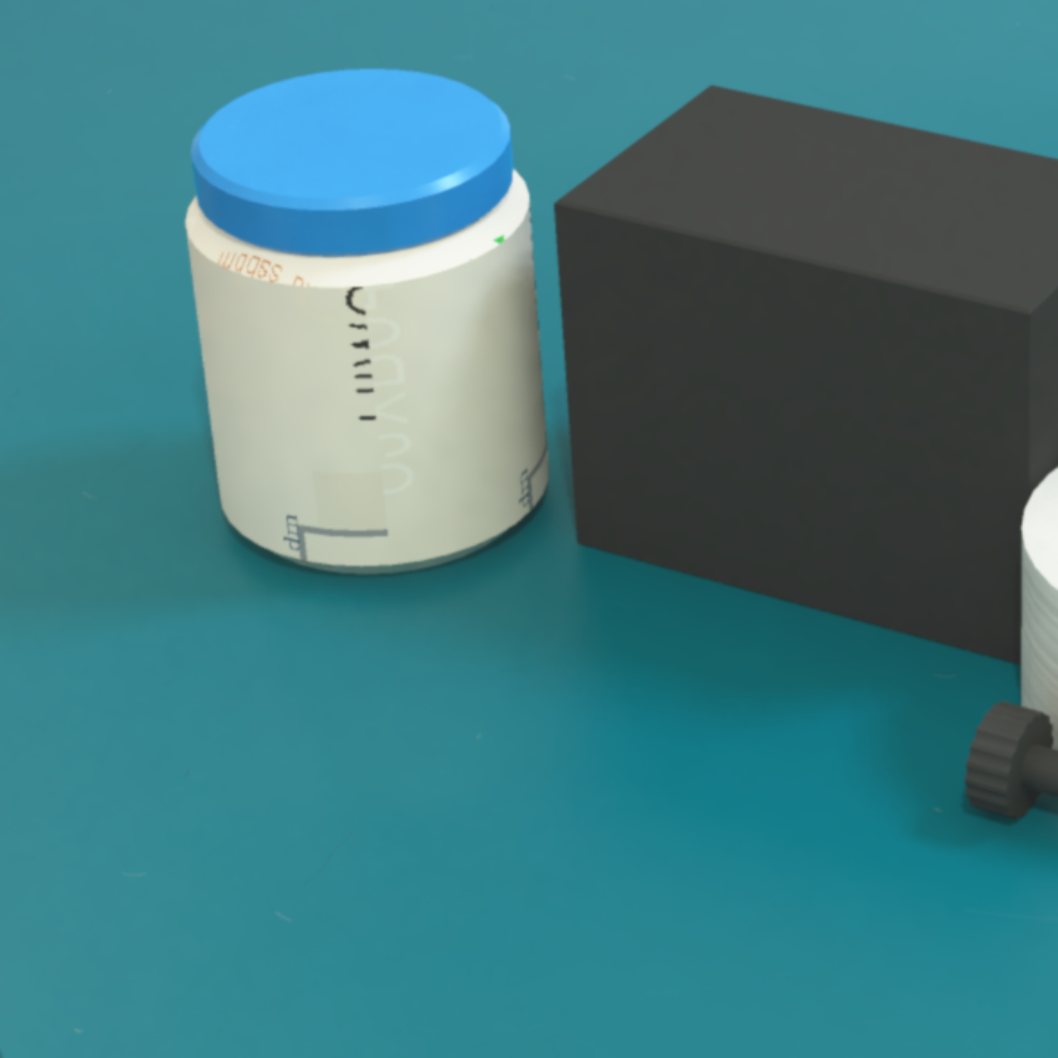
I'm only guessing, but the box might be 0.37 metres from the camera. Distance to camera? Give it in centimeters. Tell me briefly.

Close to 85.2 centimeters.

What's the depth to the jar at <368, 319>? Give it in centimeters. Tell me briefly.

86.7 centimeters or so.

